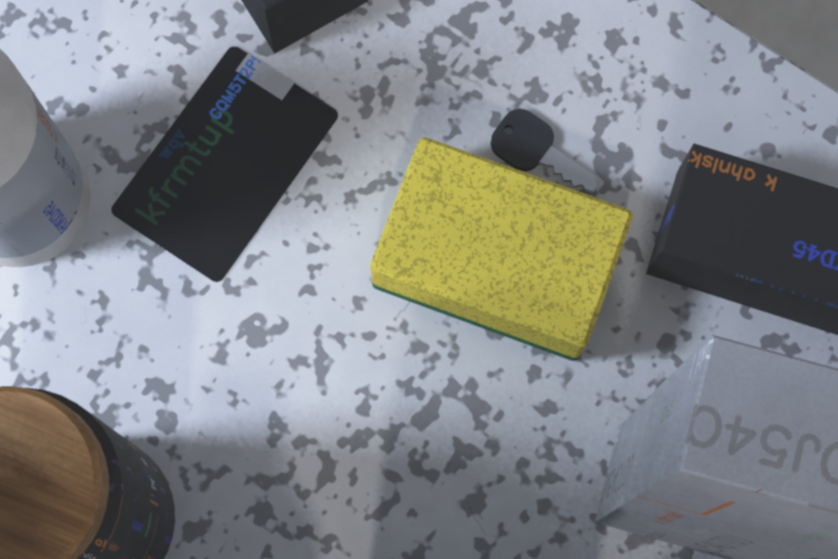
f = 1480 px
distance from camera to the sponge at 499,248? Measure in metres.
Relative to the camera, the sponge at 499,248 sits at a depth of 0.554 m.
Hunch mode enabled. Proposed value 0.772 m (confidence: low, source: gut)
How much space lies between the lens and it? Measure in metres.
The range from the camera to the sponge at 499,248 is 0.554 m.
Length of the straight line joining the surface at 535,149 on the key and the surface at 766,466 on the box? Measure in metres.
The vector from the surface at 535,149 on the key to the surface at 766,466 on the box has a length of 0.232 m.
